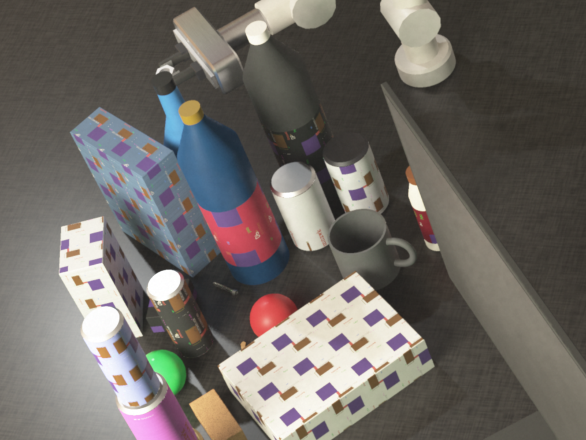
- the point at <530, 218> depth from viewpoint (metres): 2.6
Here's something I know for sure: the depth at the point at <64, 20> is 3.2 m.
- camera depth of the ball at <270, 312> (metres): 2.53
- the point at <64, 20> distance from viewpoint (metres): 3.2
